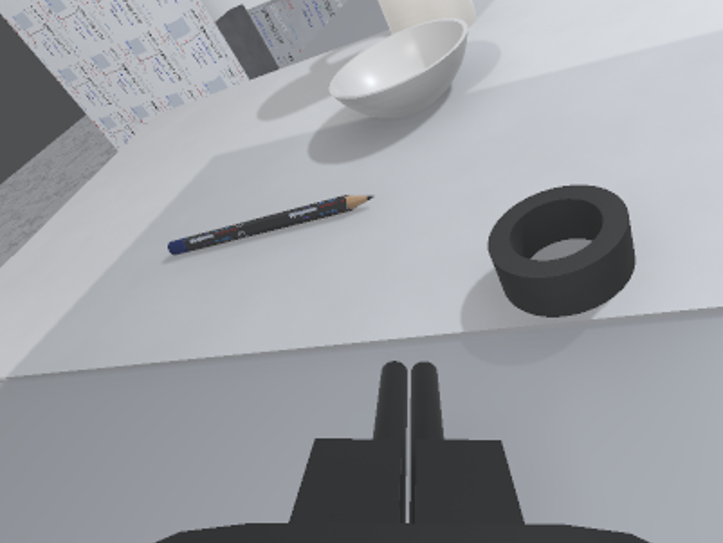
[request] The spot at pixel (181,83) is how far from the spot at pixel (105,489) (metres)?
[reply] 1.381
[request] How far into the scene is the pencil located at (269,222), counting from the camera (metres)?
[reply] 0.314
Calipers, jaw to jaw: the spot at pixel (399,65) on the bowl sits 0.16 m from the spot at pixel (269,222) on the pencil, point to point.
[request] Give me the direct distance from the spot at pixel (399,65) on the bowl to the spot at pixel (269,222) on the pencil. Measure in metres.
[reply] 0.16
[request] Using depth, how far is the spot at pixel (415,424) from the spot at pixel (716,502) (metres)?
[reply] 0.075
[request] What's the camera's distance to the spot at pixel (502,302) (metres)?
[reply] 0.197
